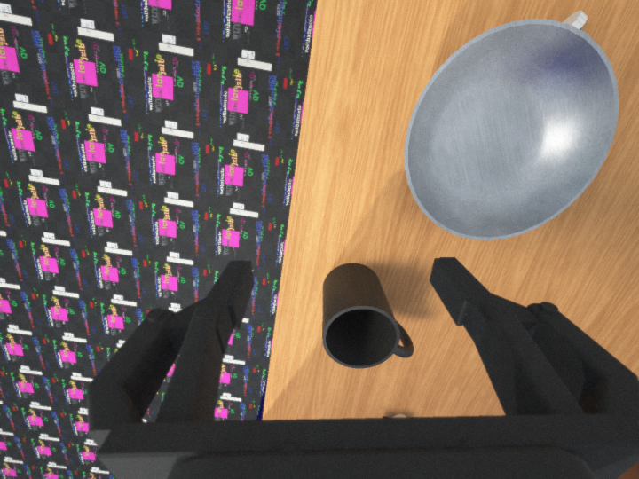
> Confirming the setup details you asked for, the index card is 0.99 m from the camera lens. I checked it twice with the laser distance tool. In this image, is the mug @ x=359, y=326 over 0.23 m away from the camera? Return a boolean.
True
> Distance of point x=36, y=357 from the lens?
1.32 m
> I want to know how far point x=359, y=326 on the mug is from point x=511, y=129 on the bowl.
0.239 m
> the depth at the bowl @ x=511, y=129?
0.239 m
